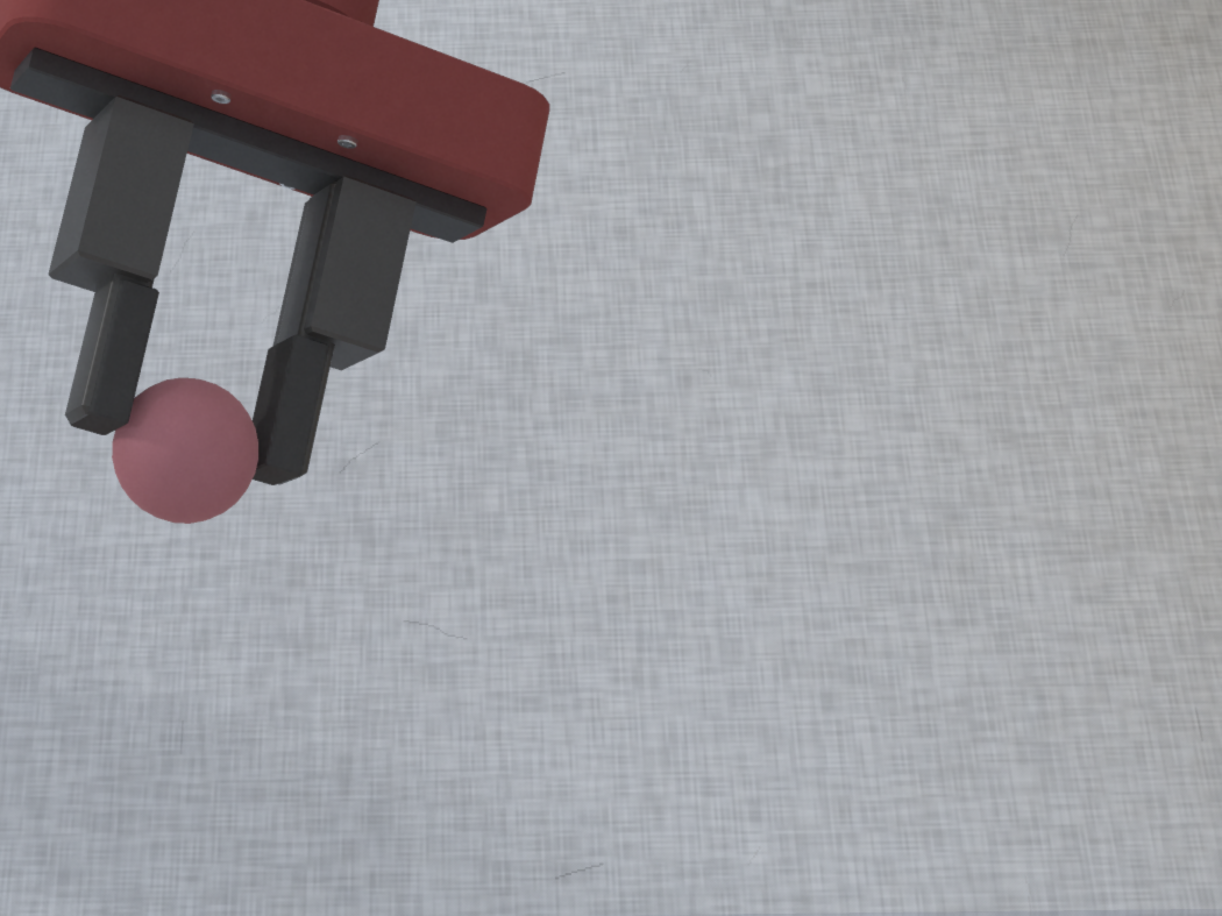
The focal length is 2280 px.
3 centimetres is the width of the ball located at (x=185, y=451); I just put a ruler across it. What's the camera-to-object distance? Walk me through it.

True size = 3.0 cm (as stated)
Edges: (130, 418), (247, 487)
Apparent size = √((247 - 130)² + (487 - 418)²) = 136 px
Distance from the camera = focal length · true size / apparent size = 2280 · 3.0 / 136 = 50.3 cm
